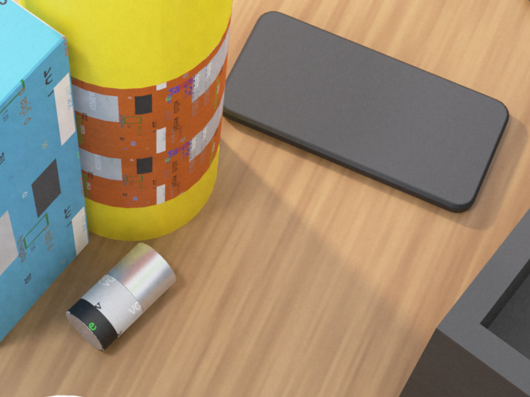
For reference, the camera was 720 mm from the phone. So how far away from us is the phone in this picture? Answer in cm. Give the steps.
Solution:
Depth ~ 72.0 cm (as stated)
Answer: 72.0 cm
